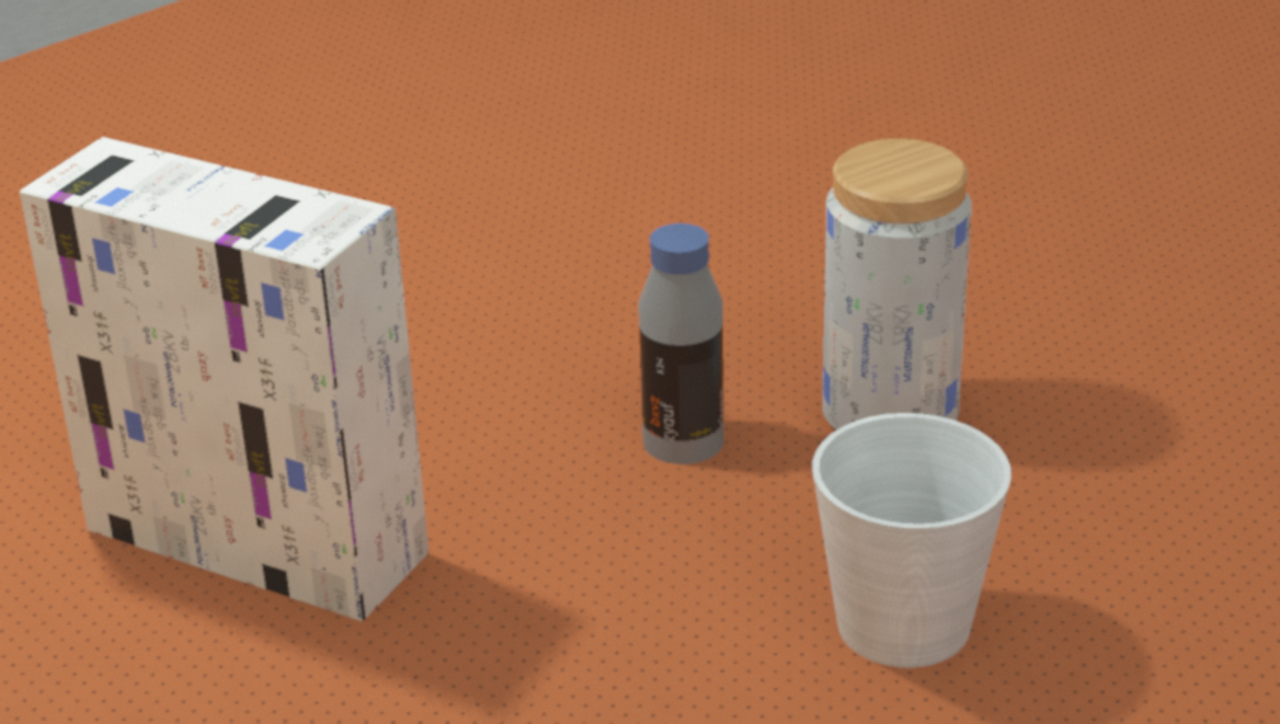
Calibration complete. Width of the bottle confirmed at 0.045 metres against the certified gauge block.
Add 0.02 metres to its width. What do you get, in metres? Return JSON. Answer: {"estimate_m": 0.065}
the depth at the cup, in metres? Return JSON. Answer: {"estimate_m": 1.067}
